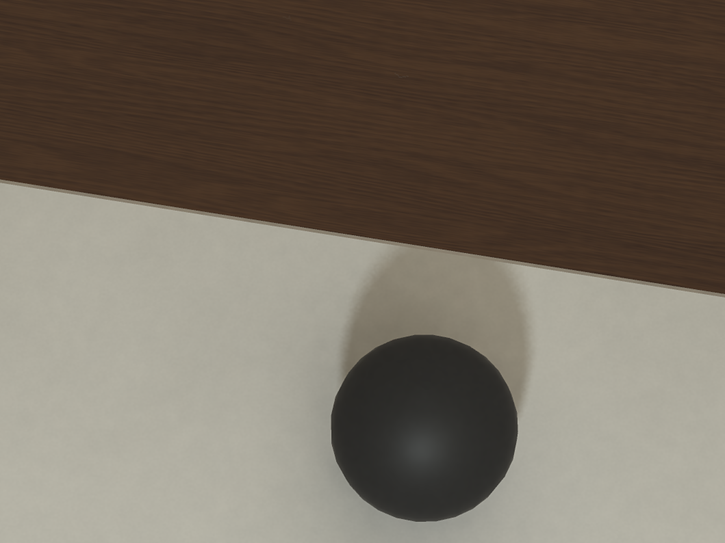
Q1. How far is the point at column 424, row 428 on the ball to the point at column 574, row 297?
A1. ~7.3 centimeters

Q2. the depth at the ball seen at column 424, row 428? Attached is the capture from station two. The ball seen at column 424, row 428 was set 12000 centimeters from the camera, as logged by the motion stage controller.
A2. It looks closer to 61.4 centimeters, so I'd double-check that 12000 centimeters.

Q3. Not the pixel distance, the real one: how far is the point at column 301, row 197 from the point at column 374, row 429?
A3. ~86.9 centimeters

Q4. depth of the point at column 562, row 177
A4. ~149 centimeters

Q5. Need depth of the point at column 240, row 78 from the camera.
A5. ~151.6 centimeters

